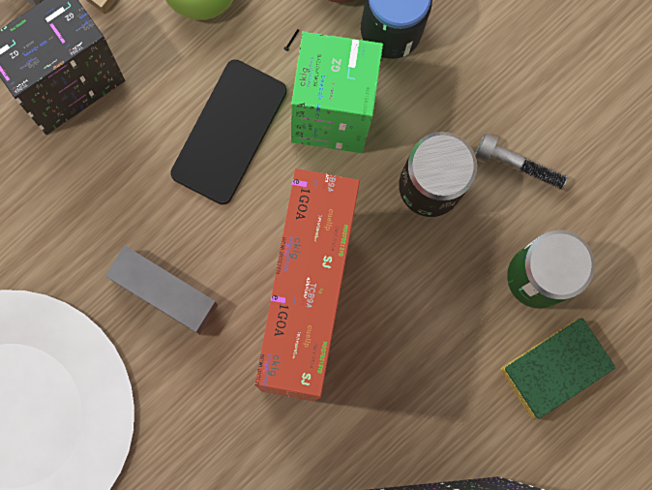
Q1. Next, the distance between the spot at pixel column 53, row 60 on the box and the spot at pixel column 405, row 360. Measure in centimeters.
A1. 46.2 cm

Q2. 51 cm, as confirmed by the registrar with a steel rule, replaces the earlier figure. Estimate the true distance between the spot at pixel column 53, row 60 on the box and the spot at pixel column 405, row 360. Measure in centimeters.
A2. 51 cm

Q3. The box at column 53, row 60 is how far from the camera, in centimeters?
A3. 144.6 cm

